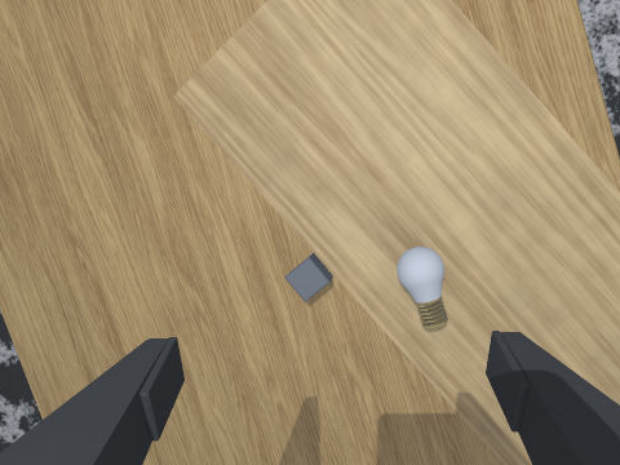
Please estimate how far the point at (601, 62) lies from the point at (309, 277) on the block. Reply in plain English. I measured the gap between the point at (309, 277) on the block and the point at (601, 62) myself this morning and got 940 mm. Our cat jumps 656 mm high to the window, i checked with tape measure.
From the point at (309, 277) on the block to the point at (601, 62) it is 940 mm.
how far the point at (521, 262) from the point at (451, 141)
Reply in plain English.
Straight-line distance, the point at (521, 262) to the point at (451, 141): 114 mm.
